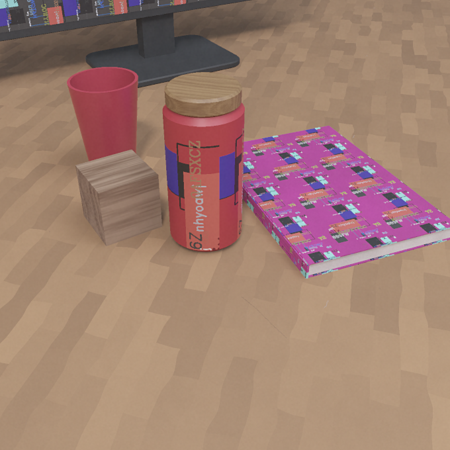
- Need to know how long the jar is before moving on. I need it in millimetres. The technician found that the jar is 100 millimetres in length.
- From what you told me, 100 millimetres.
